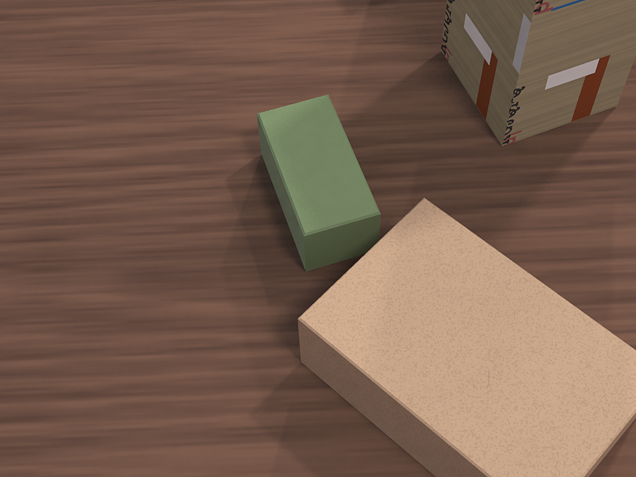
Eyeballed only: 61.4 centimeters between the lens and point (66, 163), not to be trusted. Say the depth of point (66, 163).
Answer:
Around 49.3 centimeters.
